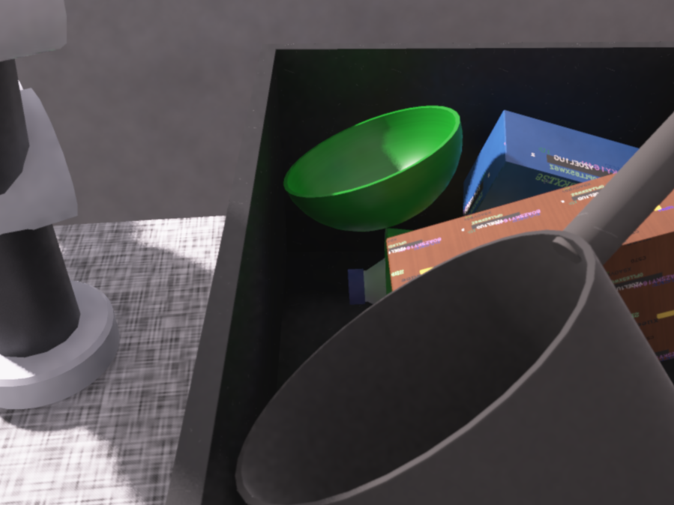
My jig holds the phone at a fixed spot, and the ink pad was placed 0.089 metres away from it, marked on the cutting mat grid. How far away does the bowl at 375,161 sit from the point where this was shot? 0.572 metres
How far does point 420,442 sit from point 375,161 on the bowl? 0.271 metres
